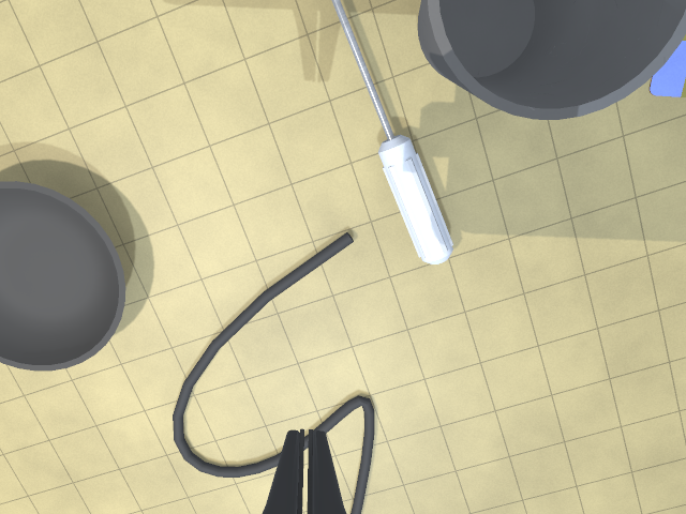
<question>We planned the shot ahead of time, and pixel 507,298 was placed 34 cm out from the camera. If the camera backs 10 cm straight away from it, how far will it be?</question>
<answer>44 cm.</answer>
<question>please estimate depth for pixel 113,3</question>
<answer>28.8 cm.</answer>
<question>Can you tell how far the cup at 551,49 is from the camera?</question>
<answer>26.6 cm.</answer>
